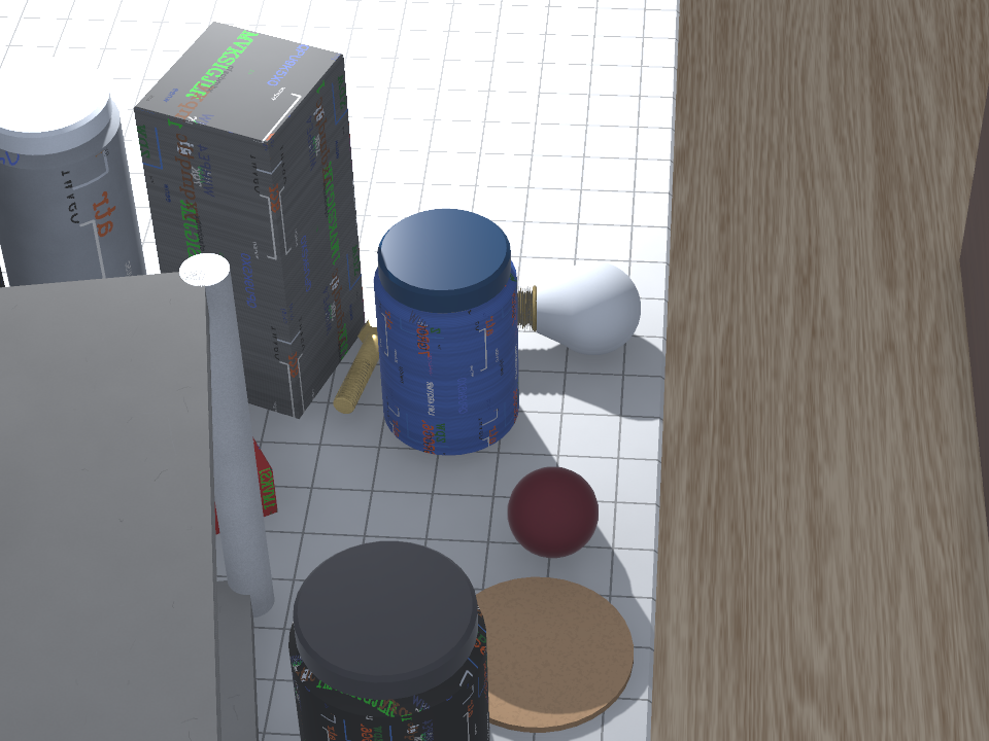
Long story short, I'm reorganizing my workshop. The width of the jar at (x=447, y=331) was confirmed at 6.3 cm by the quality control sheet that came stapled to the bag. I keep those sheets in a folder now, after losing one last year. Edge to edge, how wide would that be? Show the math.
Physical span = 6.3 cm (as stated)
So the width is 6.3 cm.
